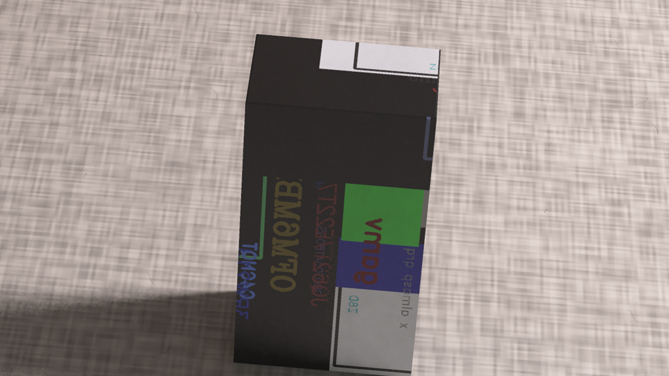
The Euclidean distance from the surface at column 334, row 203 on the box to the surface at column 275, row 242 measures 0.04 meters.
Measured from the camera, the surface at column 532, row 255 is 1.44 meters away.
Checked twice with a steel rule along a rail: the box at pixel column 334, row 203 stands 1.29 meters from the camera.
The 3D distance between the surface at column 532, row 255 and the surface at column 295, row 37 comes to 0.22 meters.
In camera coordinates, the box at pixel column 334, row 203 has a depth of 1.29 meters.
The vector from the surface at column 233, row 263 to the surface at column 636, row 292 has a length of 0.22 meters.
